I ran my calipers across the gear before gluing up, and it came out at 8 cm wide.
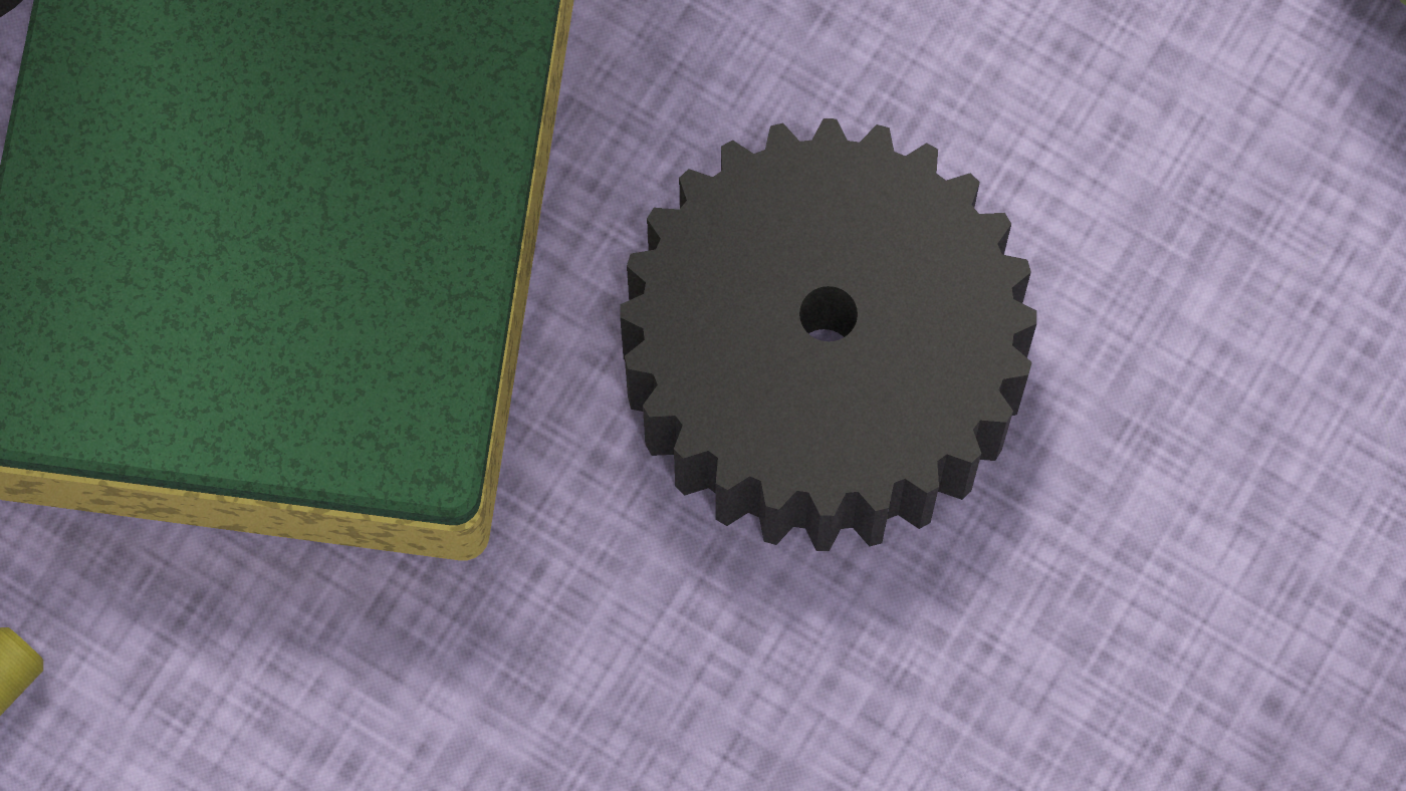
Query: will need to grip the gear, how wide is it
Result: 8 cm
